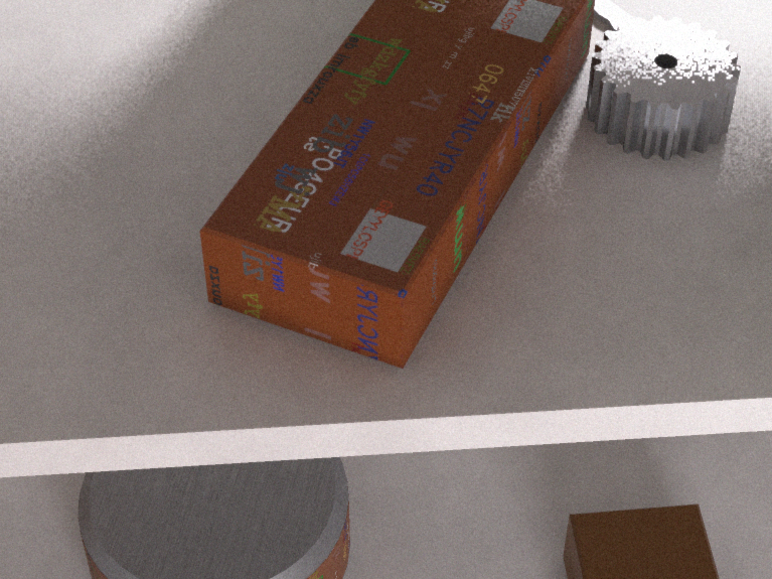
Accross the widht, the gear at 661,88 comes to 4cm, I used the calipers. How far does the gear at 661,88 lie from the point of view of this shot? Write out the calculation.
Real span = 4.0 cm, as given
Edge pixels: (589, 79), (733, 97)
Apparent span = sqrt((733 - 589)**2 + (97 - 79)**2) = 145 px
Focal length ~ 1590 px
Distance = focal length * real span / apparent span = 1590 * 4.0 / 145 = 43.9 cm
